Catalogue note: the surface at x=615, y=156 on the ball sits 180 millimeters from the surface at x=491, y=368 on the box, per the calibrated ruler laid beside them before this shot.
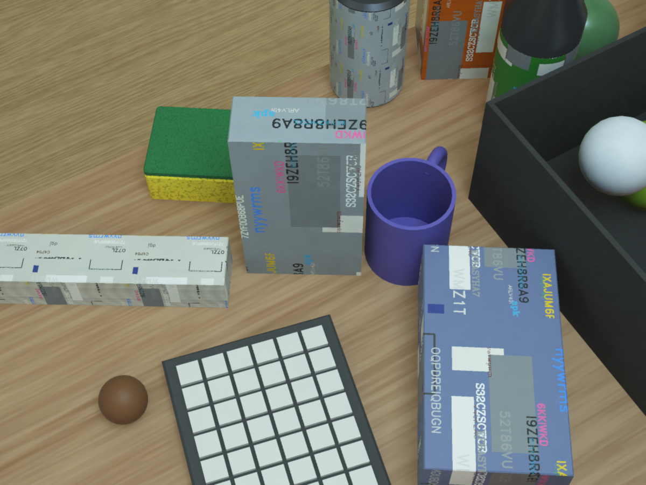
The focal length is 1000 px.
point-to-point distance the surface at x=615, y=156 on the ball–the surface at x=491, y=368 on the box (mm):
180
